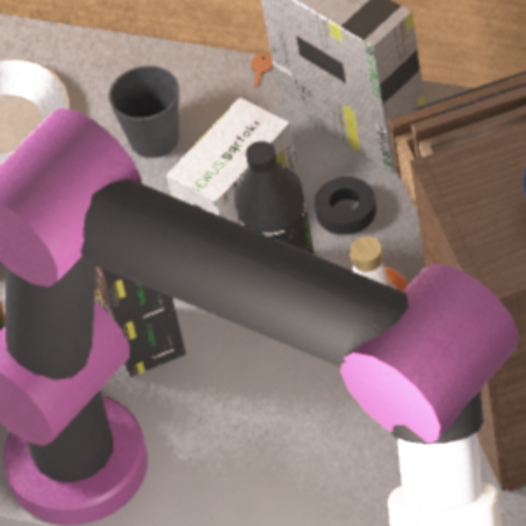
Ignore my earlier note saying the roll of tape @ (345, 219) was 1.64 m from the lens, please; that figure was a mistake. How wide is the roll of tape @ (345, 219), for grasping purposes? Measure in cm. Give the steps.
Depth ~ 383.5 cm
Edges: (315, 206), (374, 206)
Apparent span = 374 - 315 = 59 px
Focal length ~ 3690 px
Real span = depth * apparent span / focal length = 383.5 * 59 / 3690 = 6.1 cm
